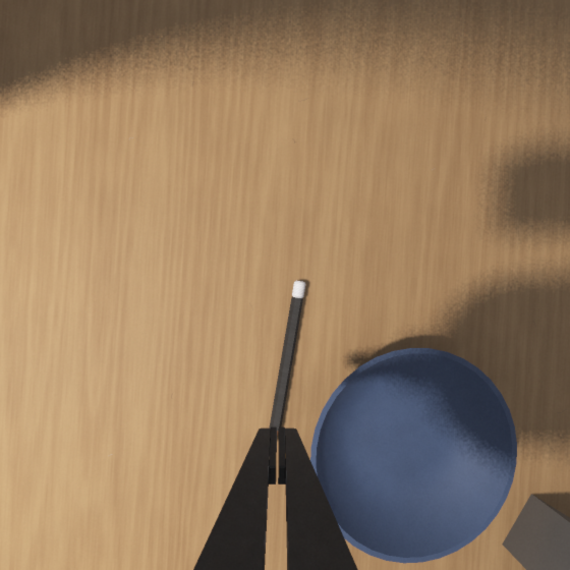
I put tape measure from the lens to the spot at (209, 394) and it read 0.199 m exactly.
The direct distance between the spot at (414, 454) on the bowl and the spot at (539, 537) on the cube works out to 0.086 m.
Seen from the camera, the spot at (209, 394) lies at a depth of 0.199 m.
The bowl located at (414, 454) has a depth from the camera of 0.207 m.
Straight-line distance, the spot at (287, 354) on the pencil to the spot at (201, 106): 0.154 m.
